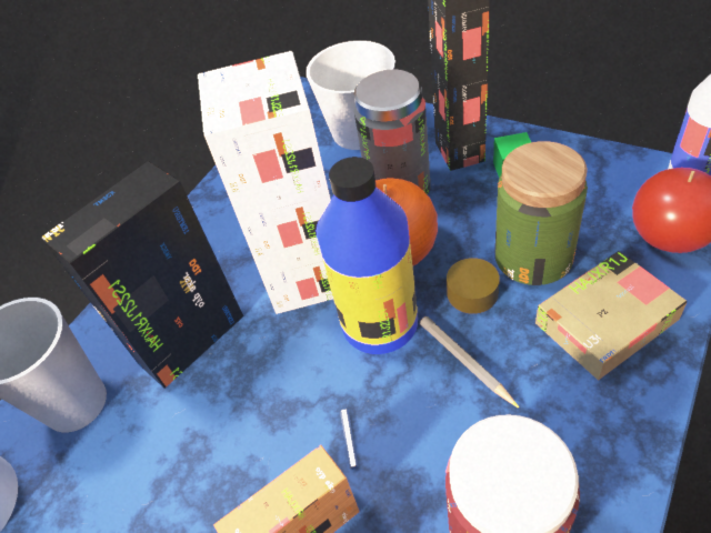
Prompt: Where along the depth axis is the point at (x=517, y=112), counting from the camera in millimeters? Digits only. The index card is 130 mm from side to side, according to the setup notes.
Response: 1653

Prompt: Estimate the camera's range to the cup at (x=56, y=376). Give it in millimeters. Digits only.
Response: 468

